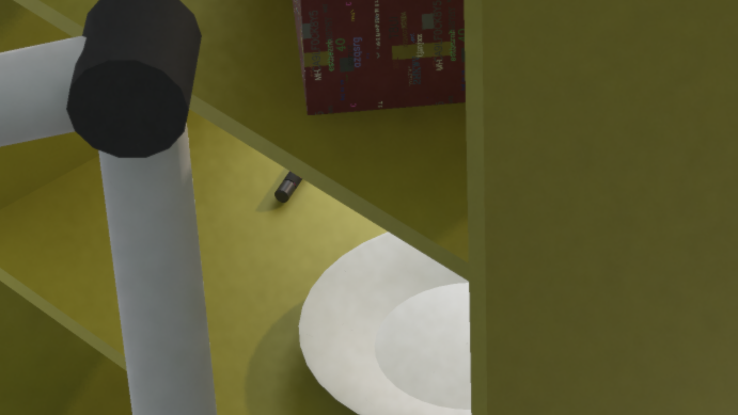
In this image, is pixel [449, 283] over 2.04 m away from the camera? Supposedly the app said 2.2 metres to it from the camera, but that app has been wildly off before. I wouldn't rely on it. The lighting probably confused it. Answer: Nope
